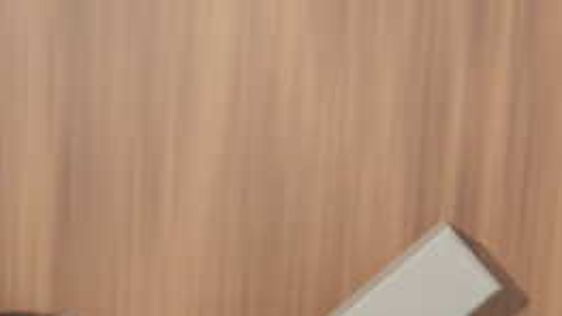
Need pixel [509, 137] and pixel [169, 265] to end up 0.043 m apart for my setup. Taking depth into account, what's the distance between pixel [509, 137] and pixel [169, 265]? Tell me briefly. My estimate is 0.1 m.
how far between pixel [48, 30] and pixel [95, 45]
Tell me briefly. The distance is about 0.013 m.
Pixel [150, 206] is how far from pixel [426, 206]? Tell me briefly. They're about 0.076 m apart.
